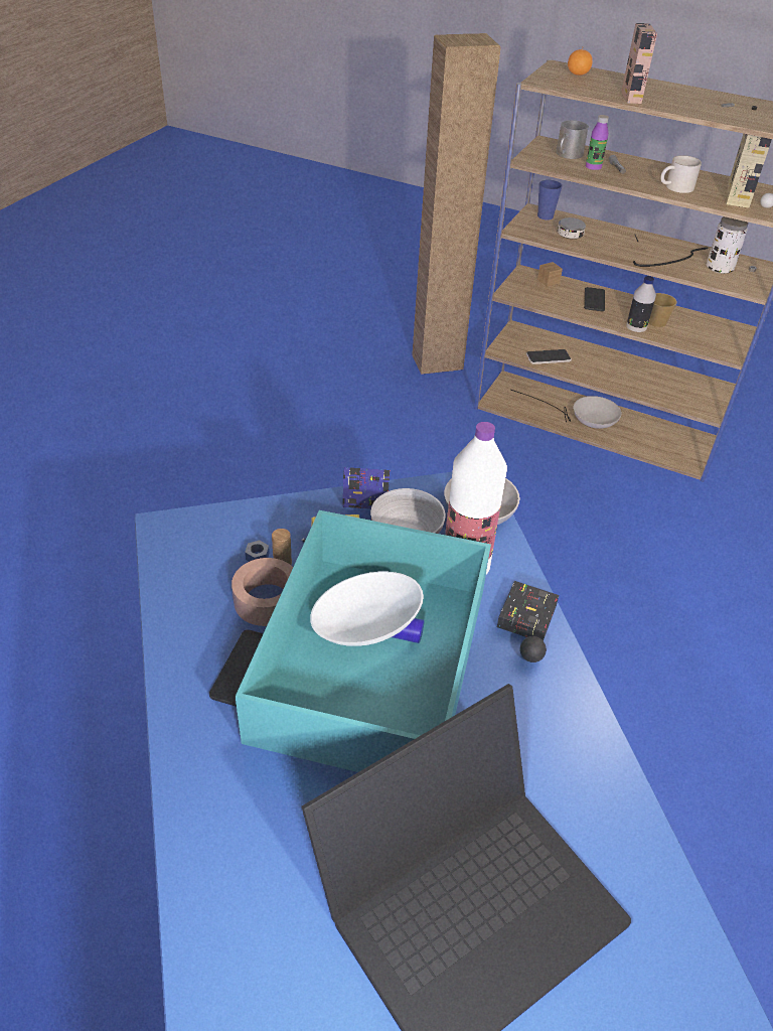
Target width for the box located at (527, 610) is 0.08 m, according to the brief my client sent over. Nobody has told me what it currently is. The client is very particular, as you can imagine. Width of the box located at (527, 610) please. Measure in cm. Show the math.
Depth ≈ 150.5 cm
Opposite edges: (504, 603), (551, 619)
Span in pixels = sqrt((551 - 504)^2 + (619 - 603)^2) = 50 px
Focal length ≈ 890 px
True span = depth * span in pixels / focal length = 150.5 * 50 / 890 = 8.5 cm
